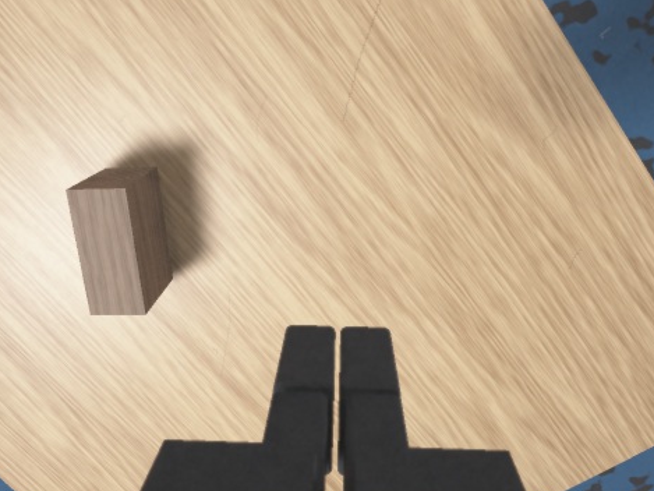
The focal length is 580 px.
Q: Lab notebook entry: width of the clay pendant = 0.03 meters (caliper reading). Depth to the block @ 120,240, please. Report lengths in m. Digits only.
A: 0.198
